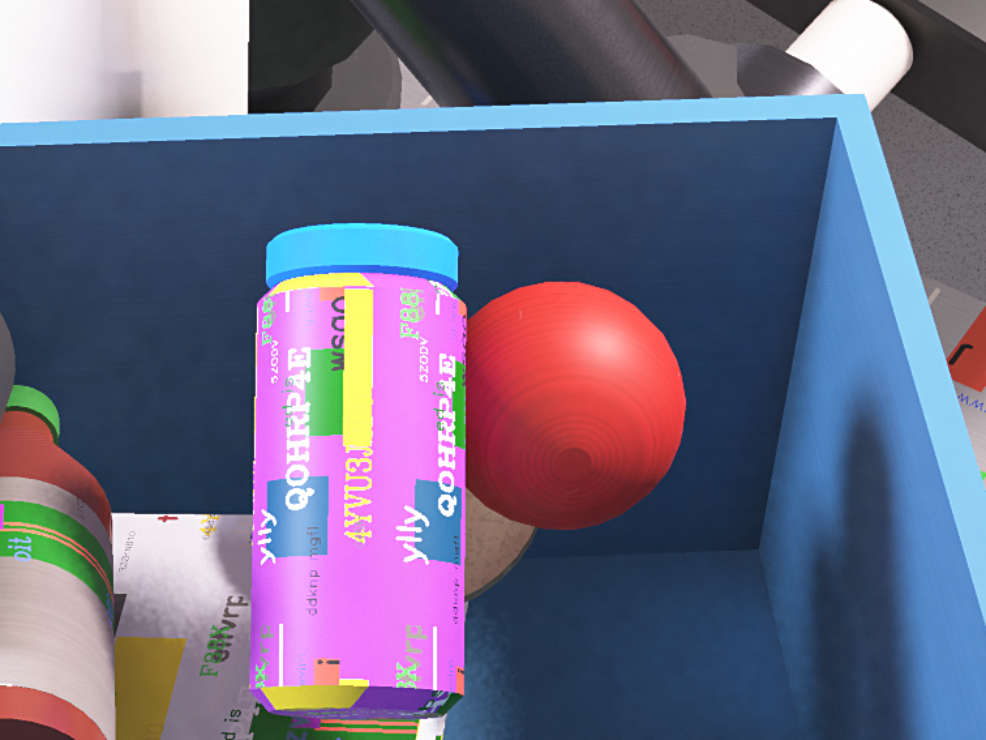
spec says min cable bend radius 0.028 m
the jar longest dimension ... 0.15 m
